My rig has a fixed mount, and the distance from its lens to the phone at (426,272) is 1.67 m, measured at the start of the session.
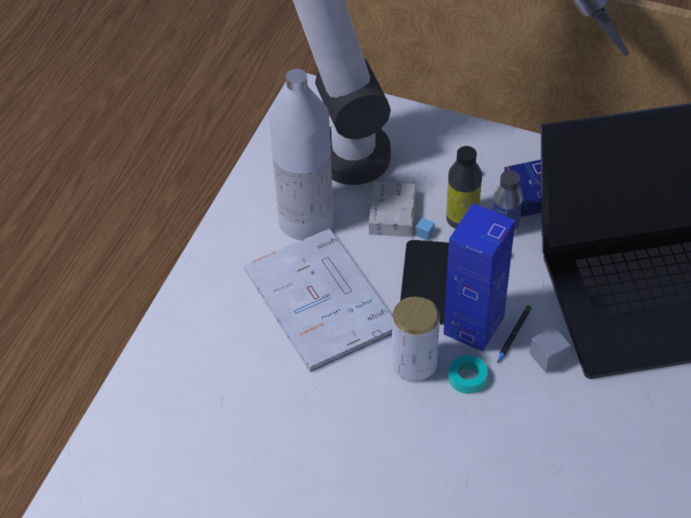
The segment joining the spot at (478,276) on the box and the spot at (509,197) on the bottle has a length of 0.19 m.
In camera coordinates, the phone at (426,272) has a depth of 1.67 m.
